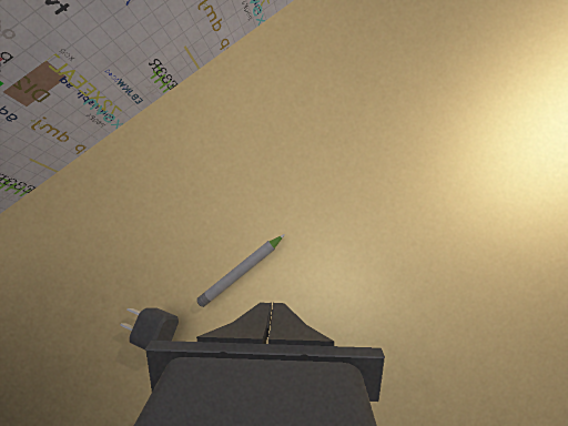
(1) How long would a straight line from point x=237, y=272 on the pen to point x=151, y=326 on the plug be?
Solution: roughly 3 inches
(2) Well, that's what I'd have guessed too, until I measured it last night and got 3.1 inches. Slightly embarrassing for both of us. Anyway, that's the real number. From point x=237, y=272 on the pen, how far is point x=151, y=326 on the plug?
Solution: 3.1 inches
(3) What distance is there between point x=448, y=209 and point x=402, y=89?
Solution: roughly 4.9 inches
